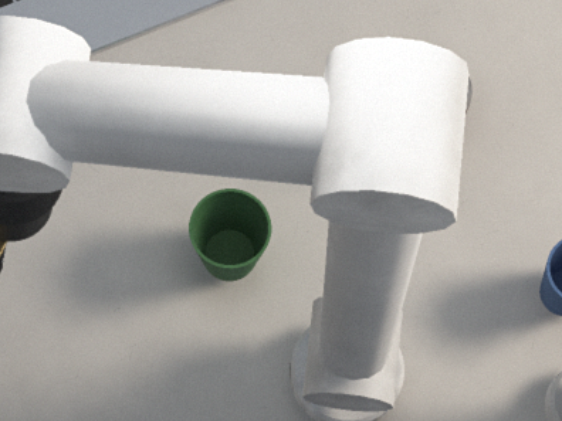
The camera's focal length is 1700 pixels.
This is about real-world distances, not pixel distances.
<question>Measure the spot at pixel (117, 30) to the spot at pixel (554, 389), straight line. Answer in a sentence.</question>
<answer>The direct distance between the spot at pixel (117, 30) and the spot at pixel (554, 389) works out to 569 millimetres.</answer>
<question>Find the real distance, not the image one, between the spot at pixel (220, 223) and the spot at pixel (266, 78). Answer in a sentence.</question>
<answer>Measured in 3D, the distance from the spot at pixel (220, 223) to the spot at pixel (266, 78) is 689 millimetres.</answer>
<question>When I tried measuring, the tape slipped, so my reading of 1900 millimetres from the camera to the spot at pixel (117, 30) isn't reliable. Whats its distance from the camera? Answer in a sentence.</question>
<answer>The z-distance from the camera to the spot at pixel (117, 30) is 1747 millimetres.</answer>
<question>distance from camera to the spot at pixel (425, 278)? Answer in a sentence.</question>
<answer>Relative to the camera, the spot at pixel (425, 278) sits at a depth of 1697 millimetres.</answer>
